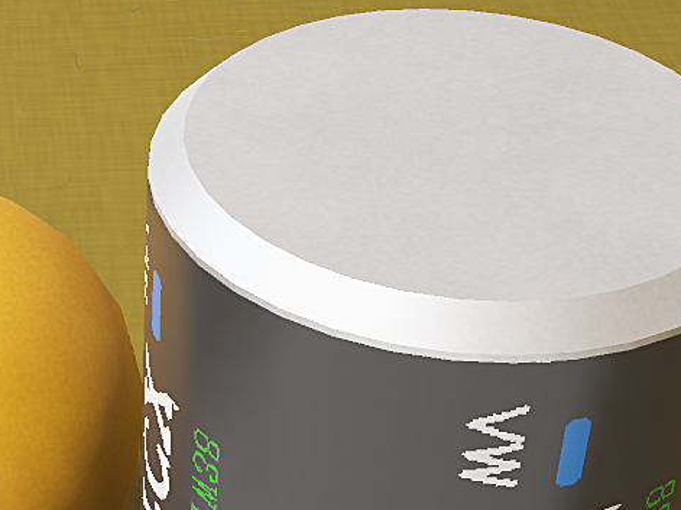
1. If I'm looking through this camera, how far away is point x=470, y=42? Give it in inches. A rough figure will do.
10 inches
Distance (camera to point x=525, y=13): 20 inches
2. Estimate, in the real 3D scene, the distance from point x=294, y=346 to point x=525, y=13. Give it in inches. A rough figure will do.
12 inches
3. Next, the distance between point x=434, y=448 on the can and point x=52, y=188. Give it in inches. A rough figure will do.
9 inches
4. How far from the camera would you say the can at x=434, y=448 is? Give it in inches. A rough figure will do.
9 inches
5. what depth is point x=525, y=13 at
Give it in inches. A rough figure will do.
20 inches
